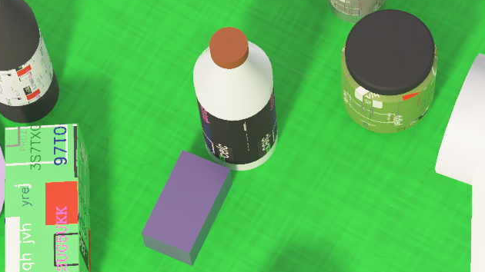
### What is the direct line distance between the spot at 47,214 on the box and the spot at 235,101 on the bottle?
0.19 m.

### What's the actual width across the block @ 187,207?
0.05 m.

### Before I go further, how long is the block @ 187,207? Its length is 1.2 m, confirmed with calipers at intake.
I think there's been a mix-up: it looks like 0.09 m, not 1.2 m.

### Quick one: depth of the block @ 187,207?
1.61 m.

